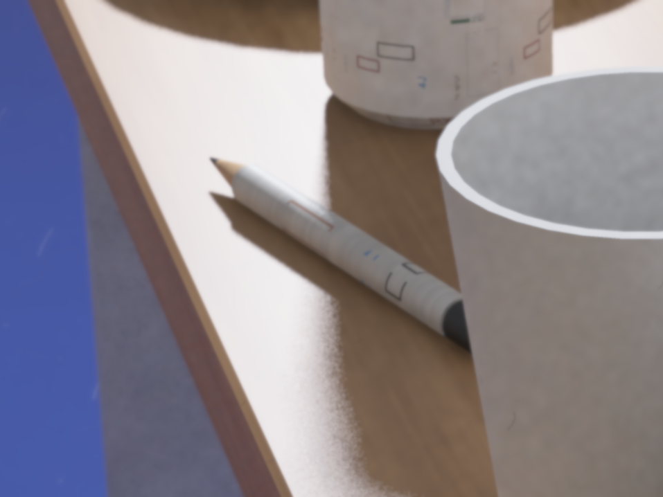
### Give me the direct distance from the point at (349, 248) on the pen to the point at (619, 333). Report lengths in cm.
19.4 centimeters

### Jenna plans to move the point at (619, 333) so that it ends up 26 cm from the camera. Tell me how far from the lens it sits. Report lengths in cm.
73.7 centimeters

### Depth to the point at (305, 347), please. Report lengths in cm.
89.5 centimeters

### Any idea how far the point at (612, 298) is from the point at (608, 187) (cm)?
7.7 centimeters

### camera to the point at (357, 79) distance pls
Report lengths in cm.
100.5 centimeters

